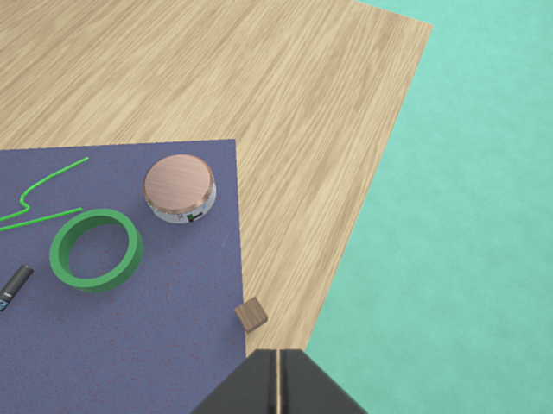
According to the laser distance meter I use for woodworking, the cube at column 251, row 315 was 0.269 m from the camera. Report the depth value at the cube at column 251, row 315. 0.269 m
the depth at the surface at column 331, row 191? 0.345 m
